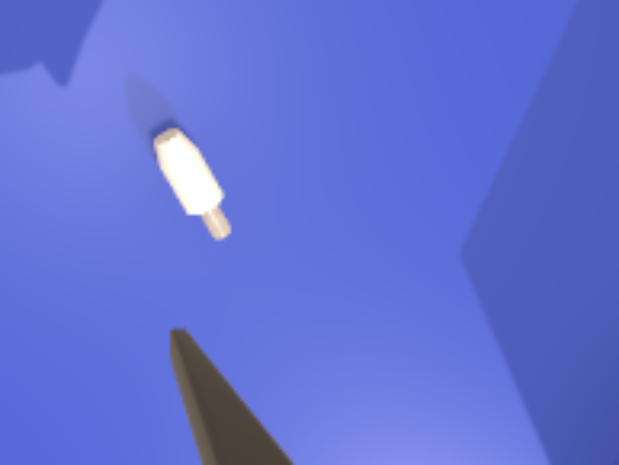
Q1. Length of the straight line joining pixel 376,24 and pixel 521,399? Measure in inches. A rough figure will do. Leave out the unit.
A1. 5

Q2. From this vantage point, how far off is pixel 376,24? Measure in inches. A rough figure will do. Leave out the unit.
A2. 10

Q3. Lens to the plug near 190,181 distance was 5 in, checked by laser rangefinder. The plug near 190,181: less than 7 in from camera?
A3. yes

